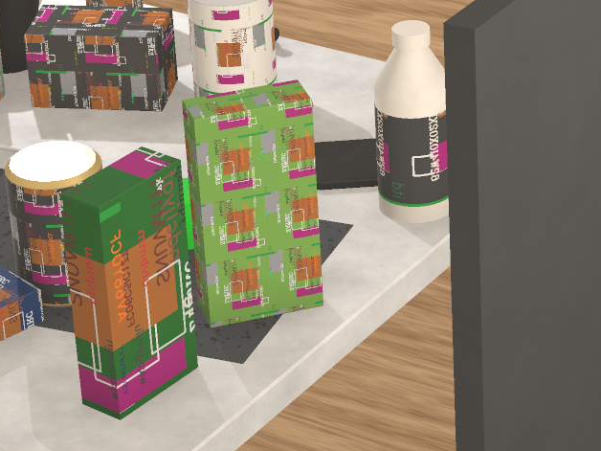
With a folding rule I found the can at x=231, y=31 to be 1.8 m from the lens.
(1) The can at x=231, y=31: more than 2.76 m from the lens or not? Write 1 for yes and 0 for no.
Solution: 0
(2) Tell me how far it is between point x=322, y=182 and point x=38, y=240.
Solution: 0.23 m
